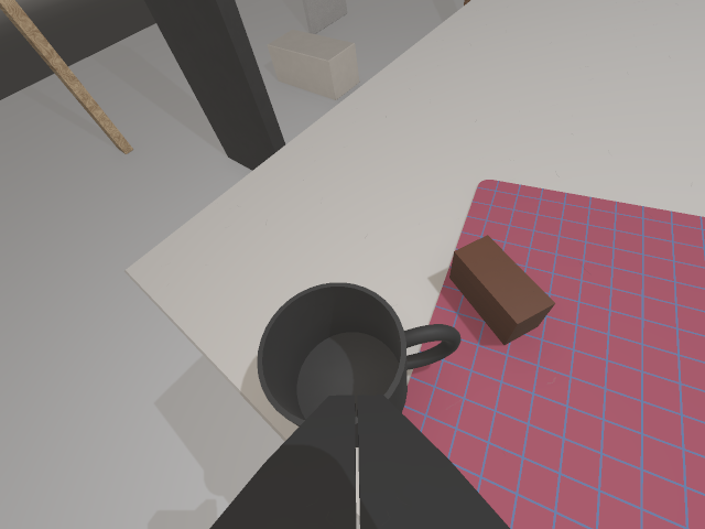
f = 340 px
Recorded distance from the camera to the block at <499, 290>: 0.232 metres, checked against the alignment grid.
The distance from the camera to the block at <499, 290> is 0.232 metres.
